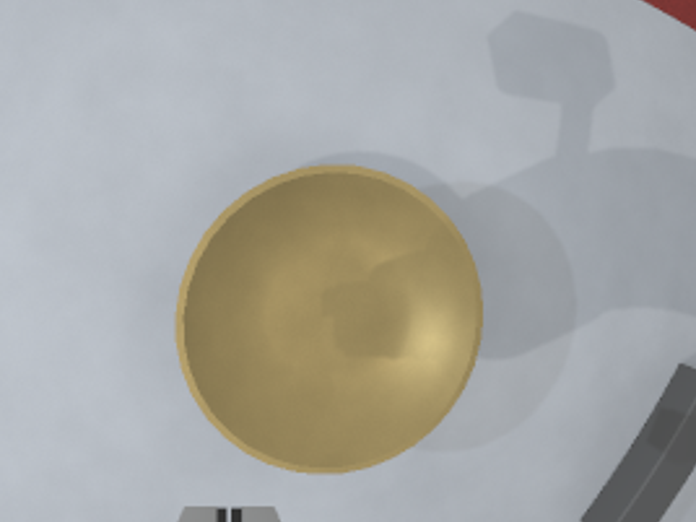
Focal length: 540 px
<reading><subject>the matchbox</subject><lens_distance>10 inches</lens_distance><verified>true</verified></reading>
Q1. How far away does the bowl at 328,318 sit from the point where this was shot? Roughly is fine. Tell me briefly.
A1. 9 inches.

